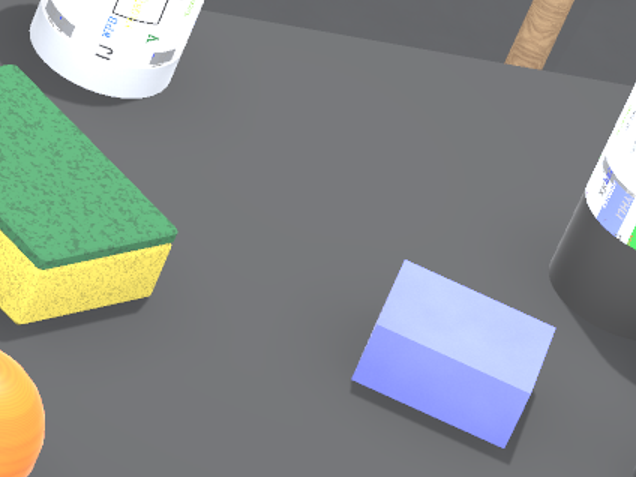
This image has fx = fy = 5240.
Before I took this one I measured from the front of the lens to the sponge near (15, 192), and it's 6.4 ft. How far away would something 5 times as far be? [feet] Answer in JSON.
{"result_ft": 32}

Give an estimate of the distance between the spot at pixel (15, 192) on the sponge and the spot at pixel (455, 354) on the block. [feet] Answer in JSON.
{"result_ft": 0.6}

